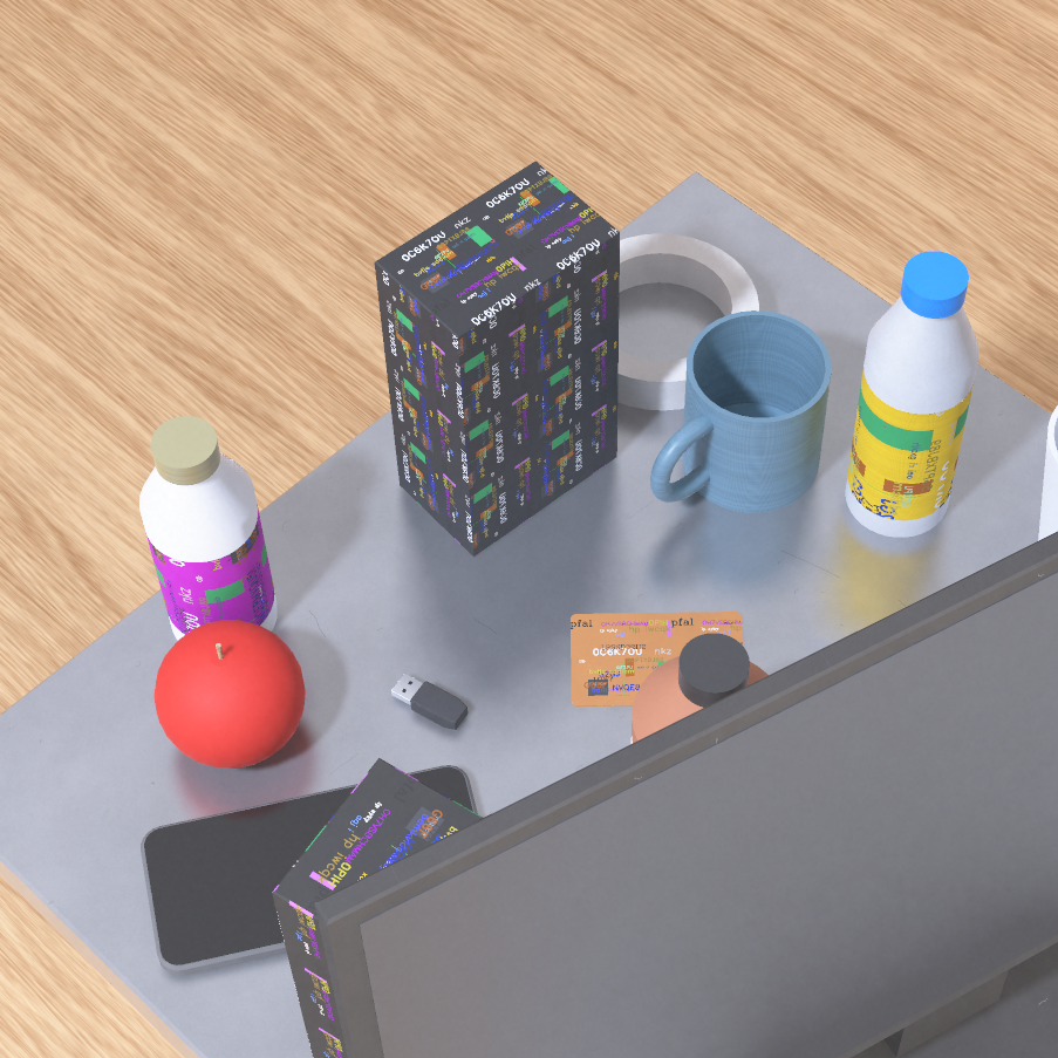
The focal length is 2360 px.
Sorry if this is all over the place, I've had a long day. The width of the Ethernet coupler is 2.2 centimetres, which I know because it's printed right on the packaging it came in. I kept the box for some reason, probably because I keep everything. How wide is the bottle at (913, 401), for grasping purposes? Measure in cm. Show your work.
Distance from the camera ≈ 113.8 cm
Opposite edges: (861, 385), (967, 402)
Apparent size = √((967 − 861)² + (402 − 385)²) = 107 px
True size = distance from the camera × apparent size ÷ focal length = 113.8 × 107 ÷ 2360 = 5.2 cm
